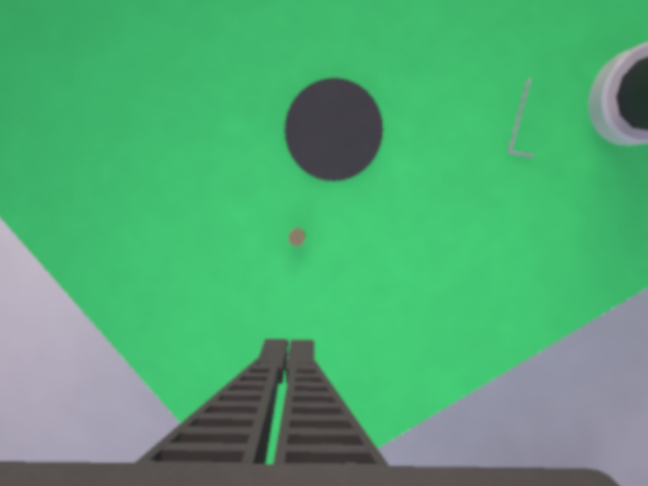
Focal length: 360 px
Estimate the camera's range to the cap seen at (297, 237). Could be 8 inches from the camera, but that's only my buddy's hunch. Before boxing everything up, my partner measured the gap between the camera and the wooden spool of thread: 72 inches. About 14.2 inches
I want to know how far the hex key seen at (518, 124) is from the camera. About 14.3 inches
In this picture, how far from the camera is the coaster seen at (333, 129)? About 14.2 inches
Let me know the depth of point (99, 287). About 15.4 inches
